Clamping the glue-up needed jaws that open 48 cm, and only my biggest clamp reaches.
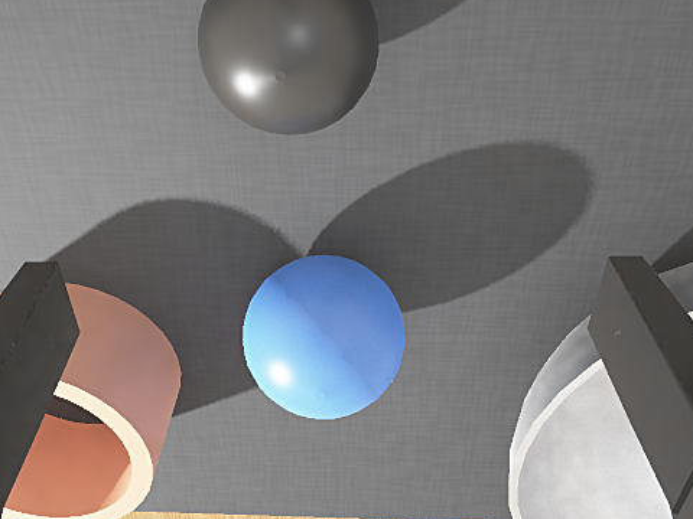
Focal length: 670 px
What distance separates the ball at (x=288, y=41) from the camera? ~15.7 cm
